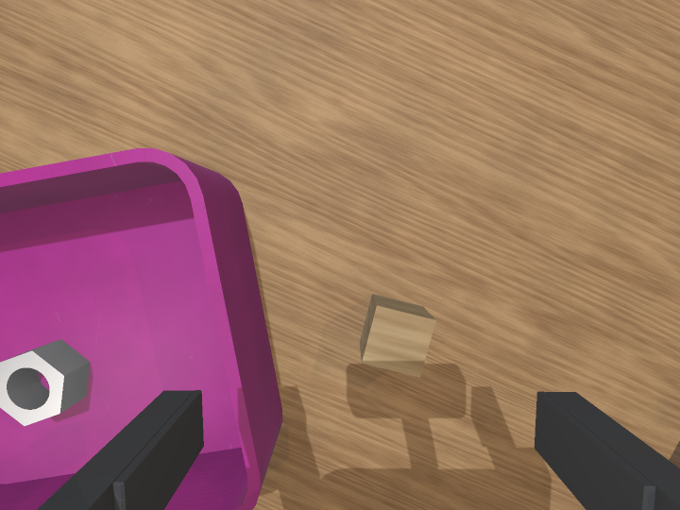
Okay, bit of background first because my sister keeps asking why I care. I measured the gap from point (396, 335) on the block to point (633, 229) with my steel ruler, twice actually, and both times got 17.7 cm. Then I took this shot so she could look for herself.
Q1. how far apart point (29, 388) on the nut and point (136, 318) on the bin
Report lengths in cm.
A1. 8.4

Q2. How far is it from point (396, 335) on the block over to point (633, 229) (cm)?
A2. 17.7

